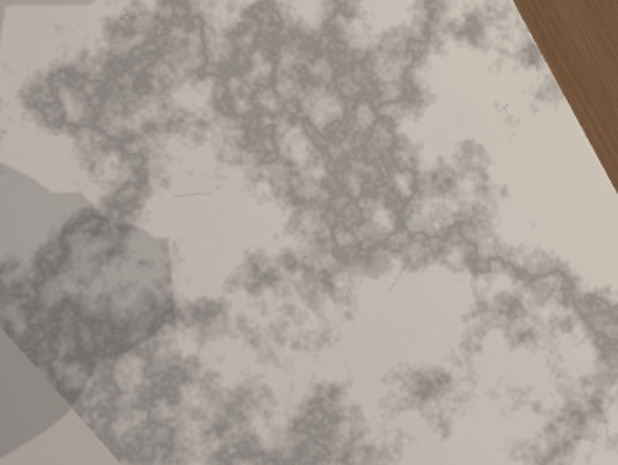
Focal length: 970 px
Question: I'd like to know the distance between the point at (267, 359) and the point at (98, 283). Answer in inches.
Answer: 2.4 in

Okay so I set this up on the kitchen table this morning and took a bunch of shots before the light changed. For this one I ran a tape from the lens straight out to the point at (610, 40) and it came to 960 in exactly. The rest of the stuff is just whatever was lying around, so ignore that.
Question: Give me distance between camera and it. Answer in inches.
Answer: It looks closer to 55.5 in, so I'd double-check that 960 in.

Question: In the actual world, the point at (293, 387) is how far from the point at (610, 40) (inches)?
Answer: 48 in

